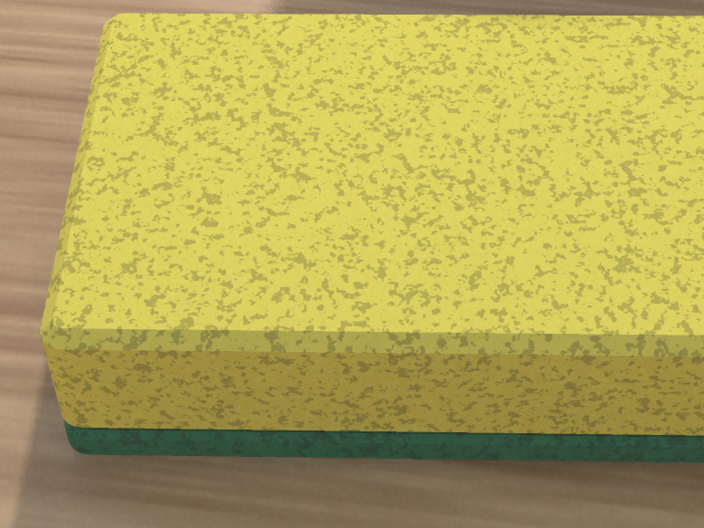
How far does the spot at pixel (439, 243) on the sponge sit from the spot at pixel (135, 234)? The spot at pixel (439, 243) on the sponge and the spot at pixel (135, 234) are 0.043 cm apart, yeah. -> It looks closer to 0.043 m, so I'd double-check that 0.043 cm.
